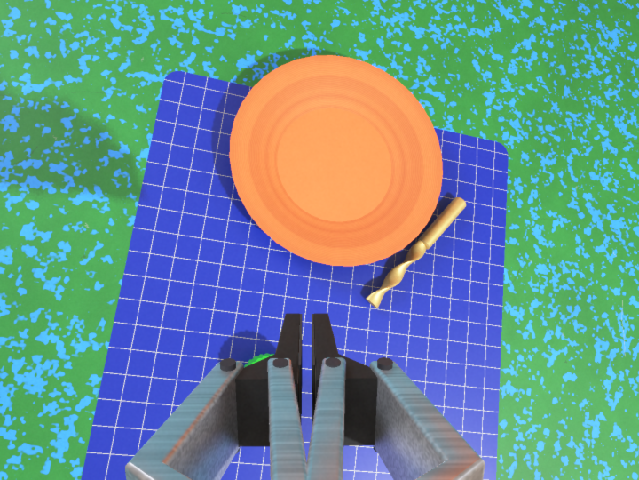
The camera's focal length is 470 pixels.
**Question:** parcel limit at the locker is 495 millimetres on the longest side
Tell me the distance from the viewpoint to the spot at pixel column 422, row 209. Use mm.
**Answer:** 333

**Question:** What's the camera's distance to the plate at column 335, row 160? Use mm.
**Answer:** 339

